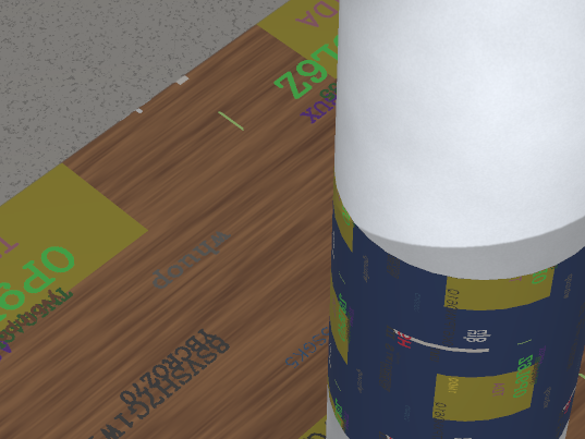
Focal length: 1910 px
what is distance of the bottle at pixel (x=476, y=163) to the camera 52.8 centimeters.
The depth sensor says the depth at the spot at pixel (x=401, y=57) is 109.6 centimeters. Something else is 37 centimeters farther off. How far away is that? 146.6 centimeters.
